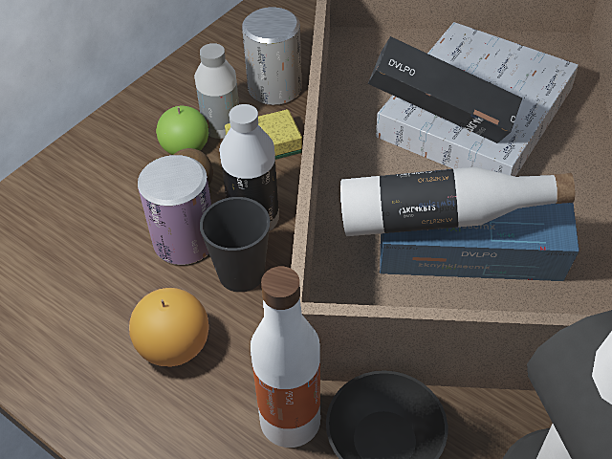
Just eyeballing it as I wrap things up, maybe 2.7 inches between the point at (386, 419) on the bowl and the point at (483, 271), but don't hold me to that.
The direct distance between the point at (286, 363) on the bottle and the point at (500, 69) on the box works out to 22.8 inches.
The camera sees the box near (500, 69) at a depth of 42.8 inches.
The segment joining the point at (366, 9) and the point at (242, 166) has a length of 16.8 inches.
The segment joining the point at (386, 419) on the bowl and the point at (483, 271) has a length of 8.1 inches.
